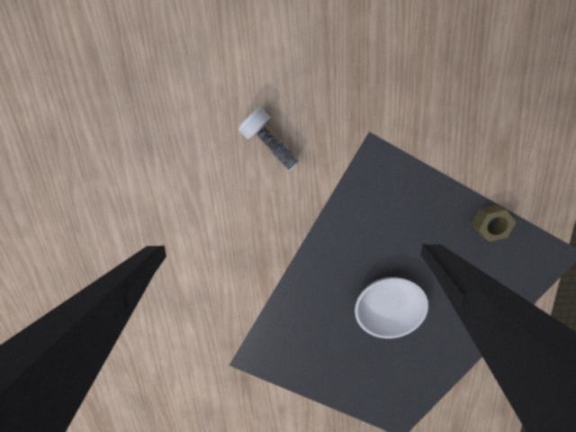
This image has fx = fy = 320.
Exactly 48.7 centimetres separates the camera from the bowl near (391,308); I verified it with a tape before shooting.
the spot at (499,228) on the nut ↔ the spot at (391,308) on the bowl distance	18.7 centimetres.
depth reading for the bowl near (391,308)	48.7 centimetres.
